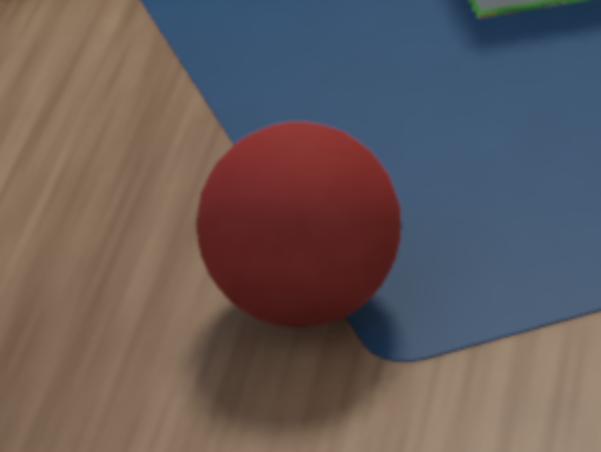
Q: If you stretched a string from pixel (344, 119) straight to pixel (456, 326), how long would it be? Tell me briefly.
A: Looks like 88 millimetres.
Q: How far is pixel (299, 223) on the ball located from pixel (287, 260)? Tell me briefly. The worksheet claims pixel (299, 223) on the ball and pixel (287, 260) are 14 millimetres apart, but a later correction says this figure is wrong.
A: About 8 millimetres apart.
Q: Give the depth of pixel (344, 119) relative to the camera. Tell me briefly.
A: About 618 millimetres from the camera.
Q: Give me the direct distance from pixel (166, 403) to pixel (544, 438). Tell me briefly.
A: Just about 78 millimetres.
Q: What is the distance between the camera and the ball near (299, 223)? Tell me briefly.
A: About 523 millimetres.
